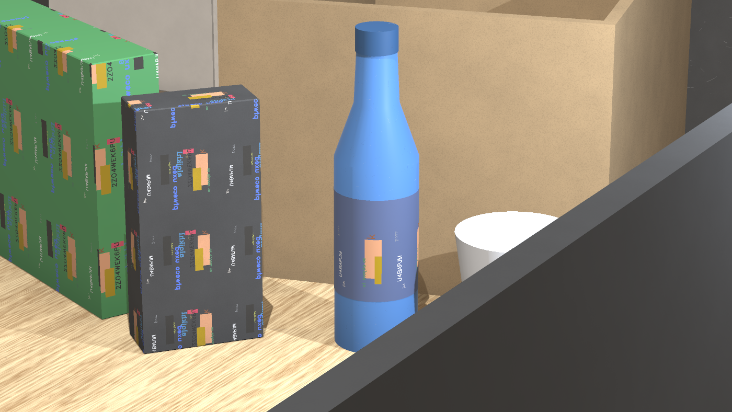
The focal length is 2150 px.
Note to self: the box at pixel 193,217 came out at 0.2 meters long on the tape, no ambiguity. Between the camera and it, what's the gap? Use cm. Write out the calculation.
Actual size = 20.0 cm (your figure)
Endpoints: (189, 89), (199, 346)
Size in pixels = √((199 - 189)² + (346 - 89)²) = 257 px
Distance = focal length × actual size / size in pixels = 2150 × 20.0 / 257 = 167.3 cm
